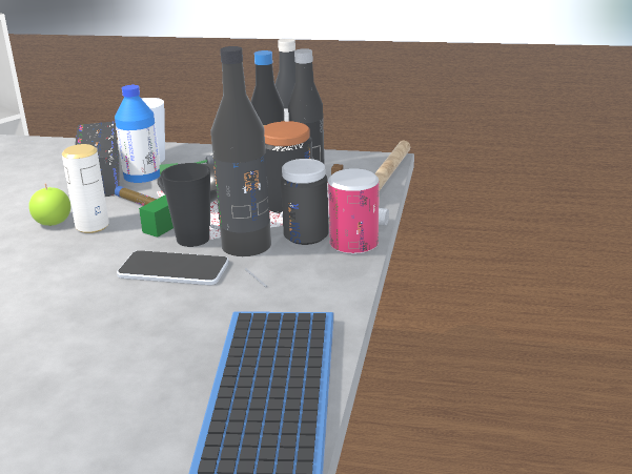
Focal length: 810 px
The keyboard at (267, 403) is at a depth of 87.4 cm.
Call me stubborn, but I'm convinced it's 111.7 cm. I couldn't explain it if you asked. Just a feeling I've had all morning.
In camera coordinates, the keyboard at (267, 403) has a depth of 87.4 cm.
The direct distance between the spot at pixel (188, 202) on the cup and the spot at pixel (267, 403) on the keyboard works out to 41.2 cm.
